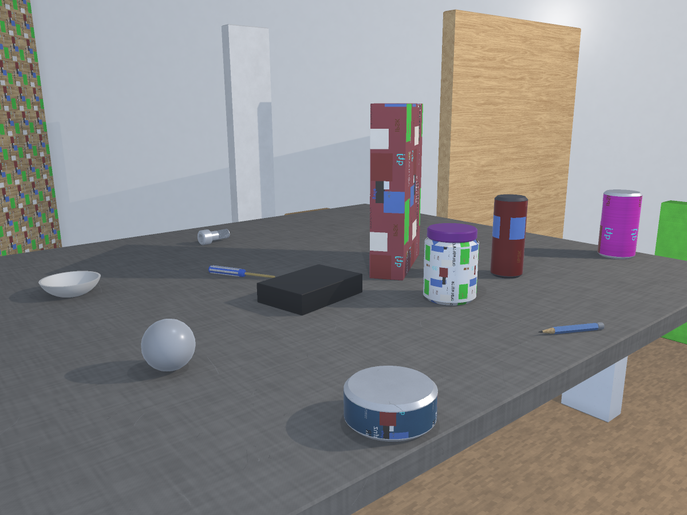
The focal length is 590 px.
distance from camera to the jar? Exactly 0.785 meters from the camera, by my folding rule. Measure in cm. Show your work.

Depth ~ 78.5 cm (given)
So the depth is 78.5 cm.
